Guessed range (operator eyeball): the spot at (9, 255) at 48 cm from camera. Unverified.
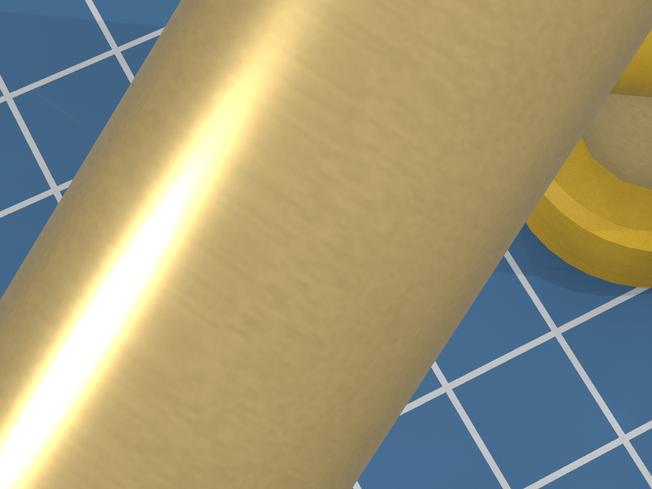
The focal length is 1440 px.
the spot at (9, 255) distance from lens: 47 cm
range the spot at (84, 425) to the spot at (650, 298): 33 cm
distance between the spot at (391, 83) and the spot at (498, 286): 31 cm
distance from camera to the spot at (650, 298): 47 cm
